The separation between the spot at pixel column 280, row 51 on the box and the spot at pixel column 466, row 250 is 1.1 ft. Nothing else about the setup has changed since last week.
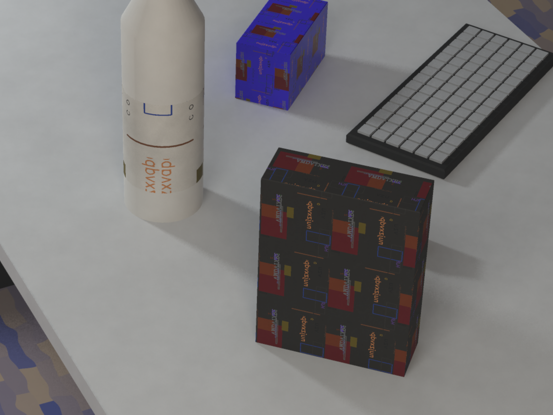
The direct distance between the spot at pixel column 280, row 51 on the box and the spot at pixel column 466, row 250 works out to 1.1 ft.
